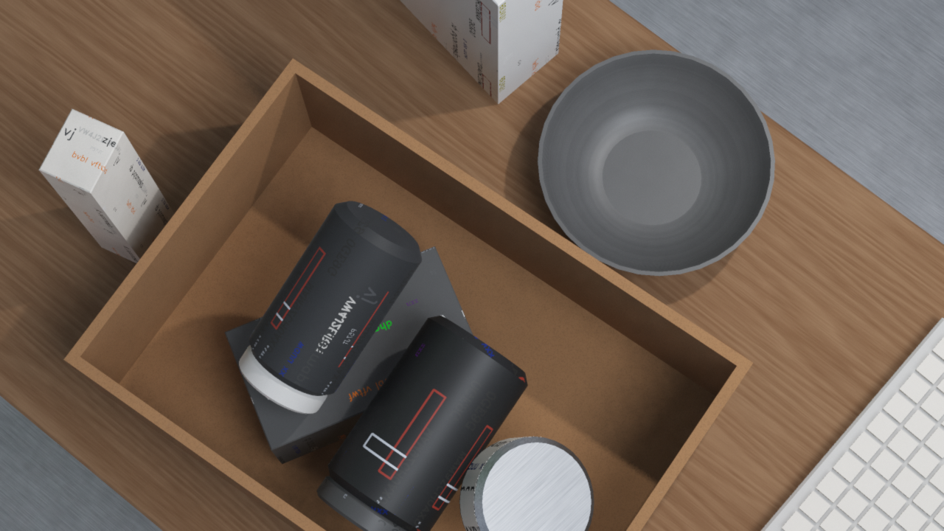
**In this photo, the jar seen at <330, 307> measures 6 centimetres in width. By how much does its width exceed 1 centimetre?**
5 centimetres.

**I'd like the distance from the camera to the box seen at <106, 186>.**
Around 108 centimetres.

